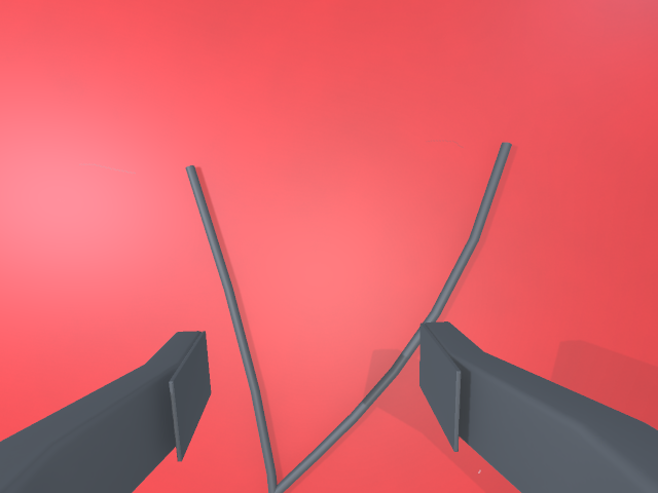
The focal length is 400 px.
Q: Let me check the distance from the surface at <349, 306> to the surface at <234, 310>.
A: Around 0.059 metres.
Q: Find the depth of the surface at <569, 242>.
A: Around 0.204 metres.
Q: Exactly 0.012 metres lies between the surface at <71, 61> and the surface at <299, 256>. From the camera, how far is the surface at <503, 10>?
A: Around 0.208 metres.
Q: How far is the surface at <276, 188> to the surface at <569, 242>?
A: Around 0.149 metres.
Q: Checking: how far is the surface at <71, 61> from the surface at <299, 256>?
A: 0.012 metres can't be right. It looks like about 0.166 metres.
